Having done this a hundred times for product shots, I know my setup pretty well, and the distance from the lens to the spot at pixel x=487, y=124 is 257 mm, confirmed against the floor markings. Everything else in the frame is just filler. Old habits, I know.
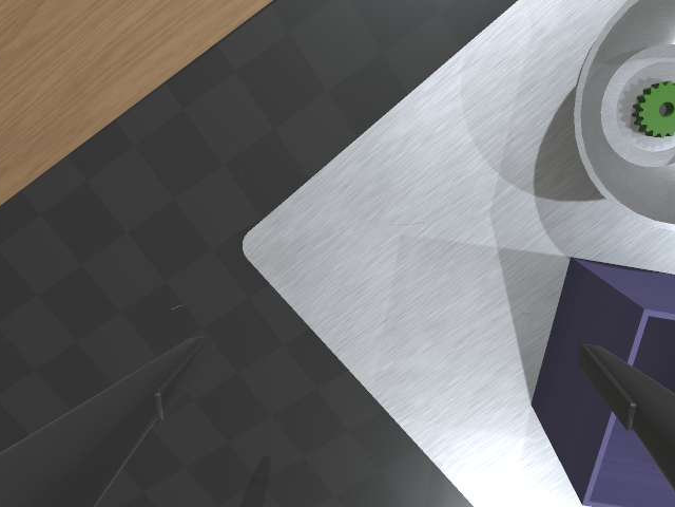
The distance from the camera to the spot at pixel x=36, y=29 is 964 mm.
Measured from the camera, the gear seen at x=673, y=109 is 235 mm away.
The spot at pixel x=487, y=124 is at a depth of 257 mm.
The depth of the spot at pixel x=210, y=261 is 293 mm.
